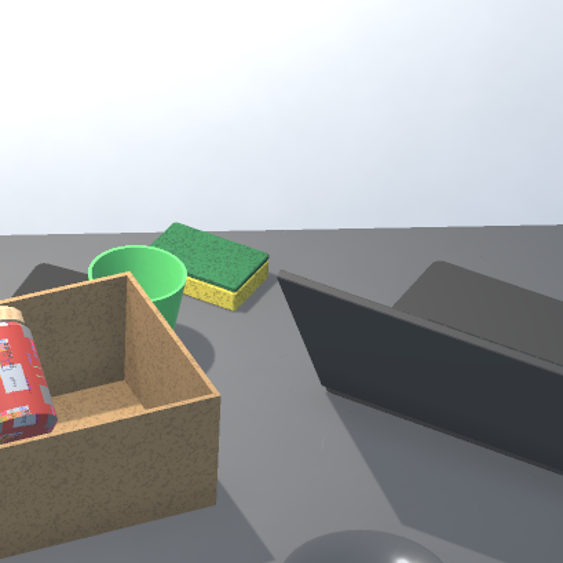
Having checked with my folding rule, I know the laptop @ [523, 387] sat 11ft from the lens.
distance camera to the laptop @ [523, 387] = 11ft.
